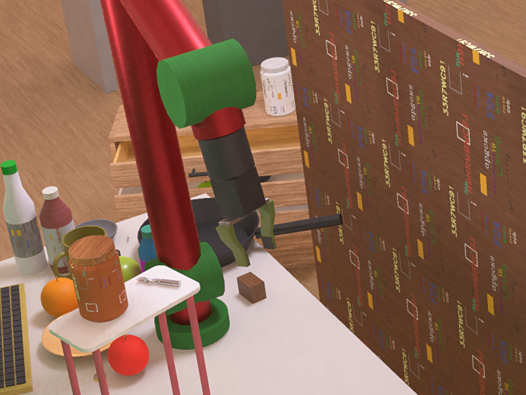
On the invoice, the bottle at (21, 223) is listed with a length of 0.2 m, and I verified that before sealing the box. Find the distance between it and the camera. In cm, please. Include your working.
Actual span = 20.0 cm, as given
Endpoints: (7, 160), (34, 274)
Apparent span = √((34 − 7)² + (274 − 160)²) = 117 px
Focal length ≈ 1470 px
Distance = focal length × actual span ÷ apparent span = 1470 × 20.0 ÷ 117 = 251.3 cm
